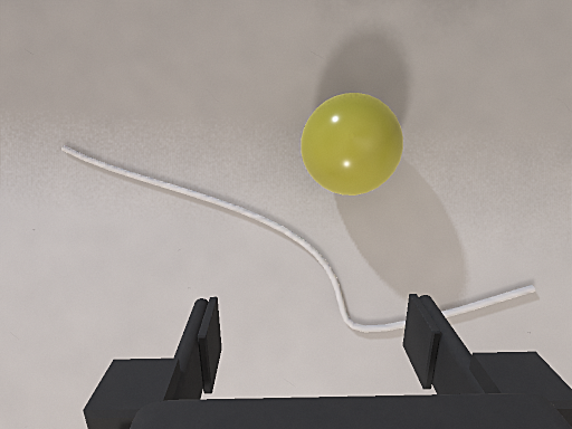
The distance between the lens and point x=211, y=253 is 294 millimeters.
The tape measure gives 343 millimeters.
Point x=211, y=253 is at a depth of 343 millimeters.
